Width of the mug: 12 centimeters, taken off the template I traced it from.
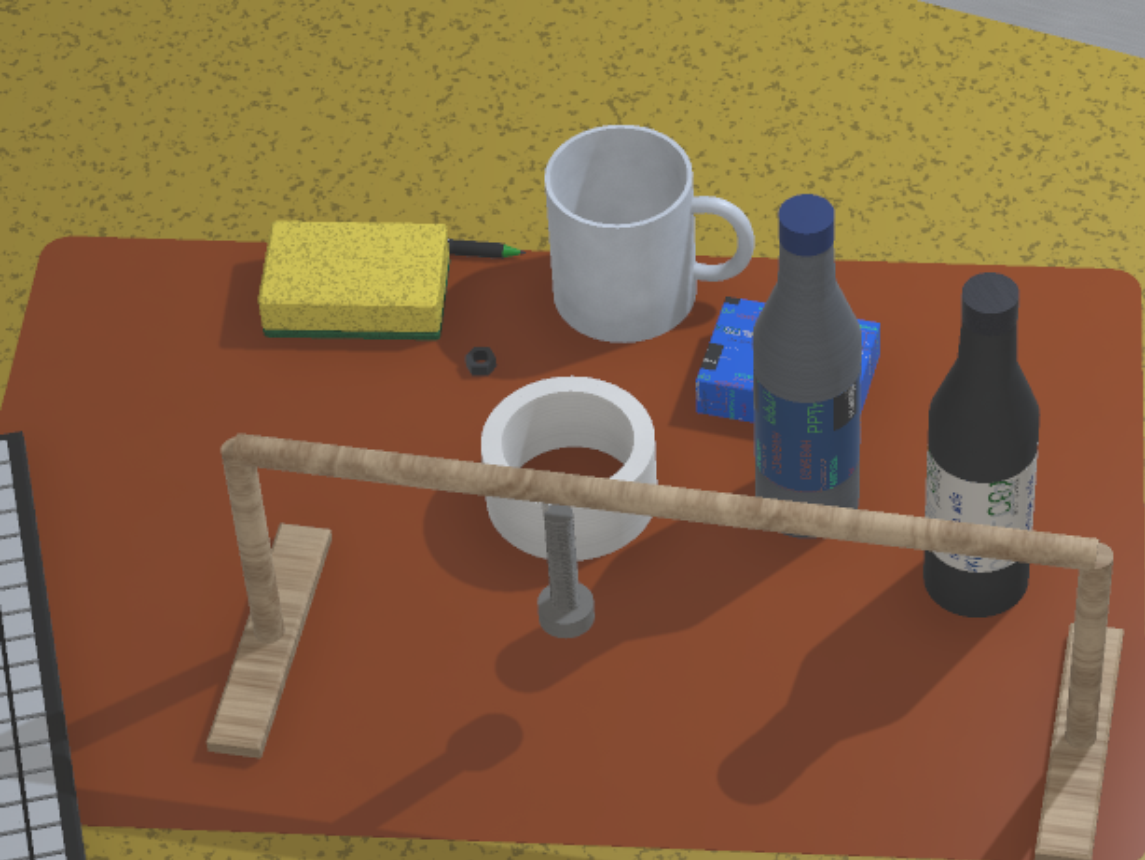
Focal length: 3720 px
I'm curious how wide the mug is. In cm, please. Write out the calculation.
True size ≈ 12.0 cm (as stated)
No estimate is needed, so the answer is 12.0 cm.
